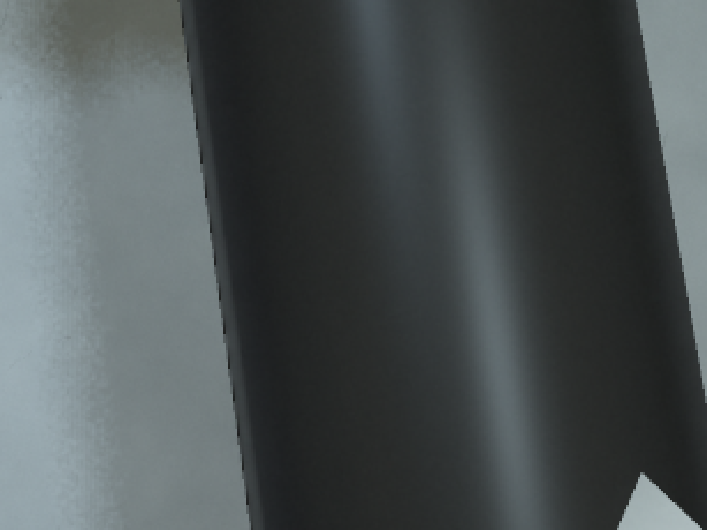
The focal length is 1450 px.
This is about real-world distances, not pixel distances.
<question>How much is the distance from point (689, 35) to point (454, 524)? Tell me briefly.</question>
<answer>It comes to 41.3cm.</answer>
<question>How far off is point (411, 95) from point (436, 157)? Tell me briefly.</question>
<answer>0.8cm or so.</answer>
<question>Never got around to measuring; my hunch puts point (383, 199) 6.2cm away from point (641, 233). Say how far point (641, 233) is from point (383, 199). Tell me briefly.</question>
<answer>About 3.3cm.</answer>
